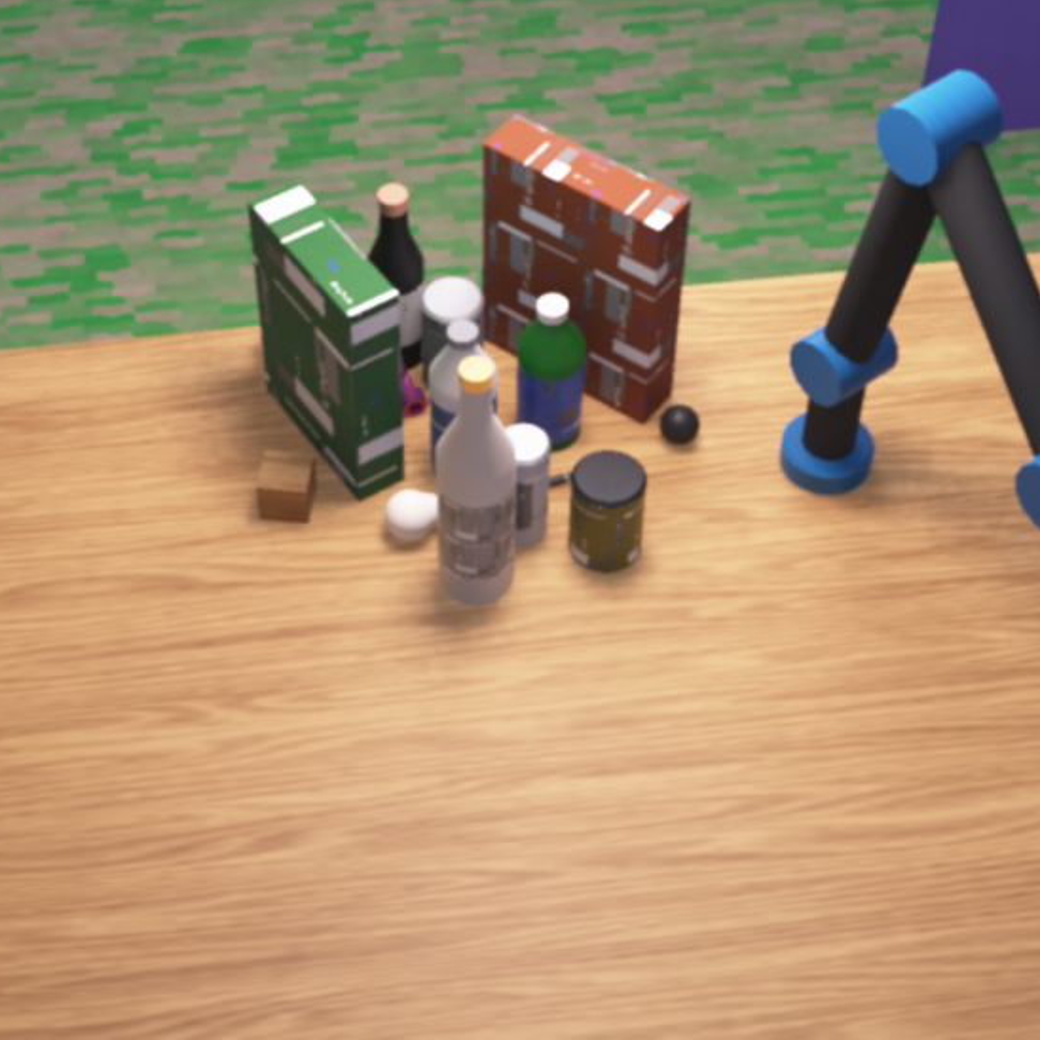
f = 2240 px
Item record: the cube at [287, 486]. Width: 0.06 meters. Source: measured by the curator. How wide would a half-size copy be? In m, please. Going by the figure you gave, it's 0.03 meters.
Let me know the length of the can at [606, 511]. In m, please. 0.12 meters.
